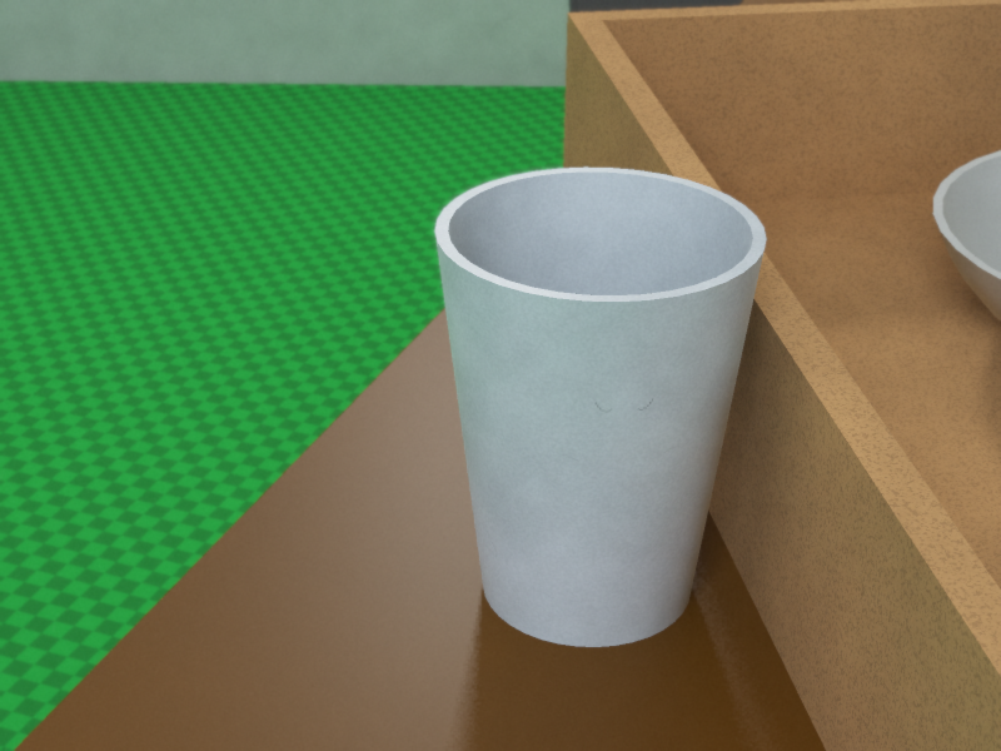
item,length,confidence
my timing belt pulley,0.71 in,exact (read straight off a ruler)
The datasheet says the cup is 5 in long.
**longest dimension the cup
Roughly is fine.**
The overall length of the cup works out to 5 in.

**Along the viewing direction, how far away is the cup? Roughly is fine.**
The camera sees the cup at a depth of 17 in.

